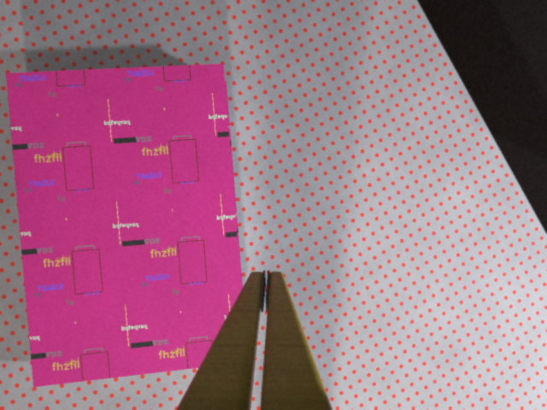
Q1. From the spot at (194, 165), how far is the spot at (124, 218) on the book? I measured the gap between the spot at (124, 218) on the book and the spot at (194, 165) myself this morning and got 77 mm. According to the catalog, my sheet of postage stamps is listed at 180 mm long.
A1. 77 mm

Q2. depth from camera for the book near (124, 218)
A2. 291 mm

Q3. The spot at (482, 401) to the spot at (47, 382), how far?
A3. 440 mm

